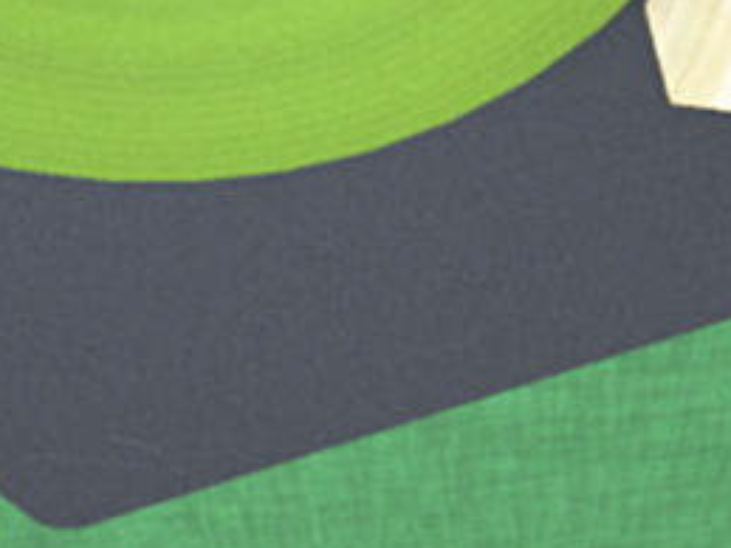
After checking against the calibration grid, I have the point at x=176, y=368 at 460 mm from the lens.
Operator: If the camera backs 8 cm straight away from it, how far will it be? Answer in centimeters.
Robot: 54 cm
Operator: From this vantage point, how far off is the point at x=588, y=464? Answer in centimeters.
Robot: 52 cm
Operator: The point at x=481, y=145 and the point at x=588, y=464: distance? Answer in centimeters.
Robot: 16.4 cm
